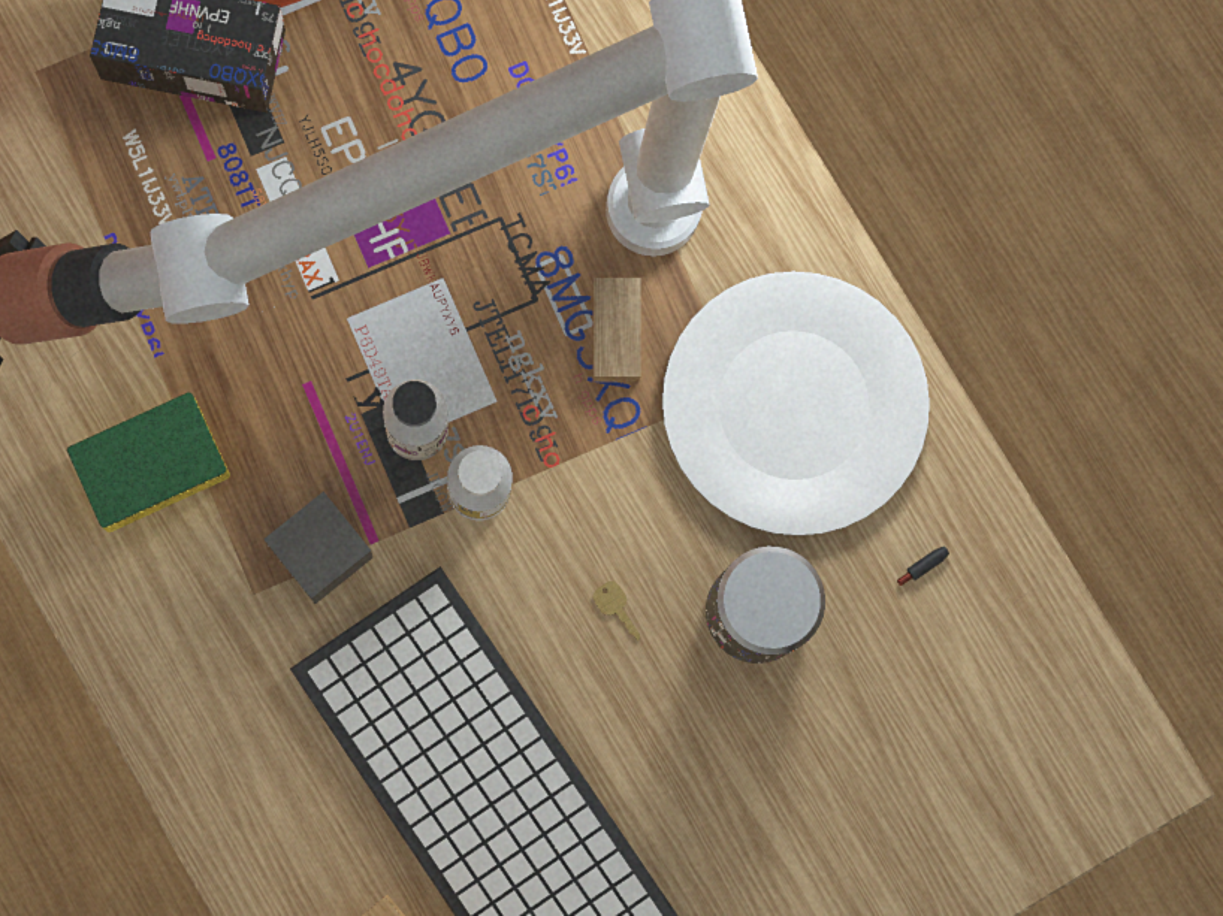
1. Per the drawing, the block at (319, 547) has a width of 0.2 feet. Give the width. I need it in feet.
0.2
